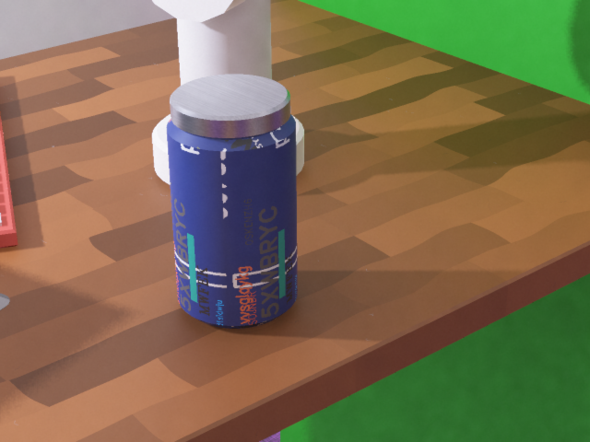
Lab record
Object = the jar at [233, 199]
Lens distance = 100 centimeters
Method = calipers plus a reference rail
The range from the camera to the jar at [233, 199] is 100 centimeters.
